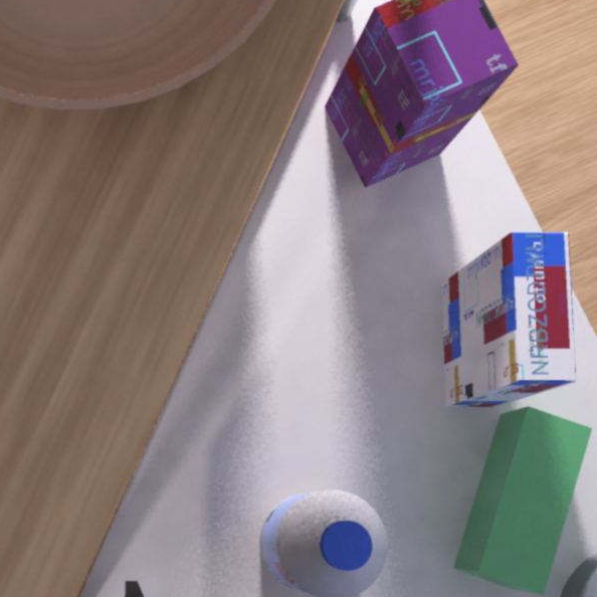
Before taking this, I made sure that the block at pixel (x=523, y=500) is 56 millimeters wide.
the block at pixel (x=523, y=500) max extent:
100 millimeters.
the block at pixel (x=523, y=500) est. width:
56 millimeters.
